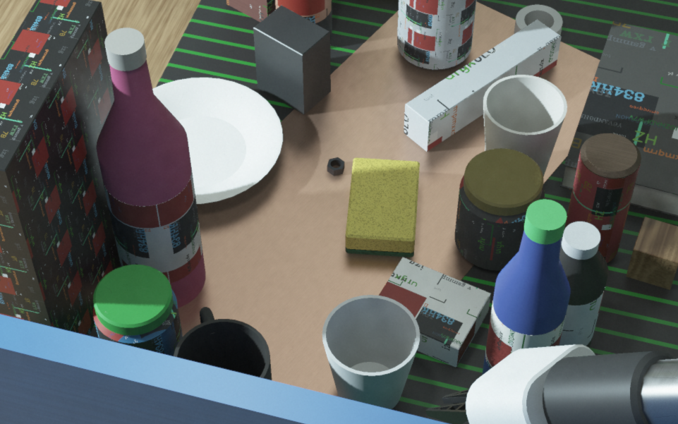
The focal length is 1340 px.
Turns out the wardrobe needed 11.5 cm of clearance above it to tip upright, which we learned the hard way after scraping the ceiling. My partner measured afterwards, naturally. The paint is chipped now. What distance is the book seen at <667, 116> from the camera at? The camera sees the book seen at <667, 116> at a depth of 134.8 cm.
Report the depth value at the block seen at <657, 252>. The block seen at <657, 252> sits 122.5 cm from the camera.
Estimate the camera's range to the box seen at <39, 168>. The camera sees the box seen at <39, 168> at a depth of 103.1 cm.
